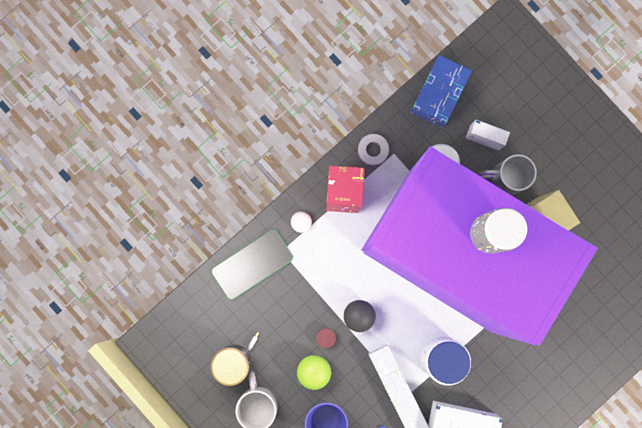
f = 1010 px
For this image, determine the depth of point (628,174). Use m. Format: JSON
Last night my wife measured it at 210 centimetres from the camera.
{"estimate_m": 2.1}
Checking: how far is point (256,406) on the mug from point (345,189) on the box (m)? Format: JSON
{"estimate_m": 0.5}
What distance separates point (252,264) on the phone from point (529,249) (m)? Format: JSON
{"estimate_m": 0.63}
